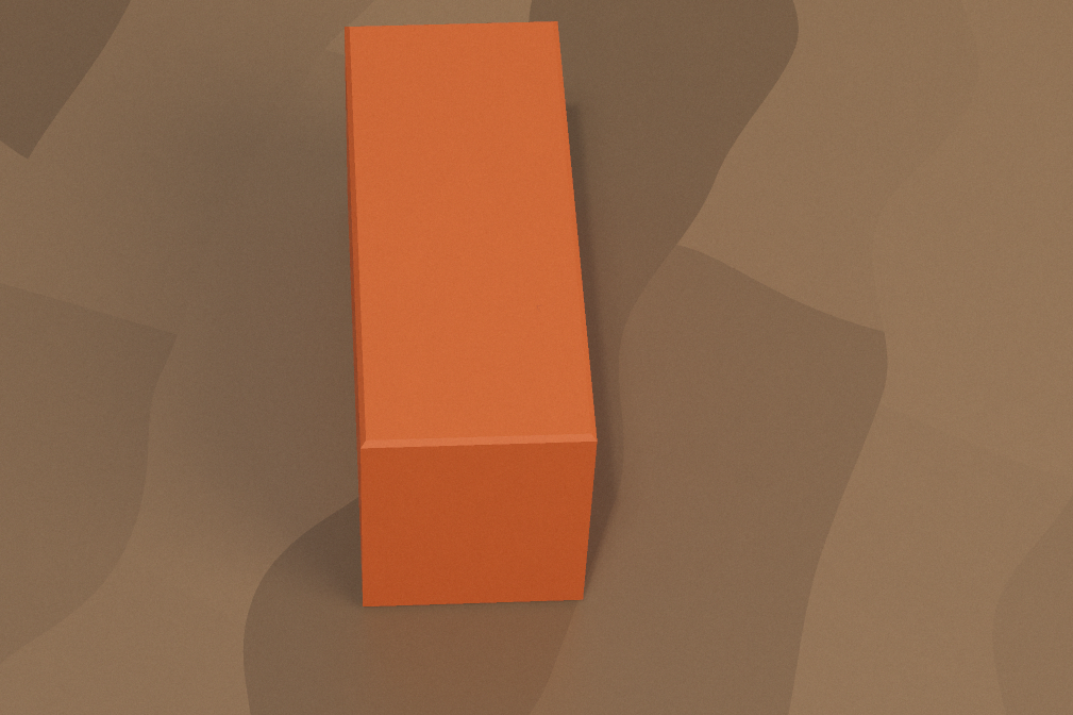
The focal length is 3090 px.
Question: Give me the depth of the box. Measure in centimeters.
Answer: 45.2 cm

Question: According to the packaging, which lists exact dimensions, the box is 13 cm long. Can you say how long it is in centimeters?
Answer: 13 cm

